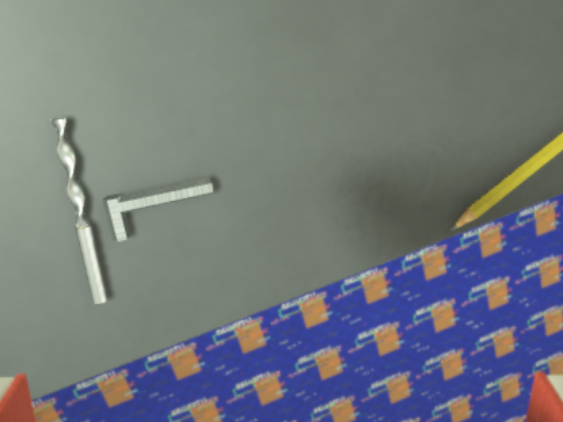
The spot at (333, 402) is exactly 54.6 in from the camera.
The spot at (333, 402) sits 54.6 in from the camera.
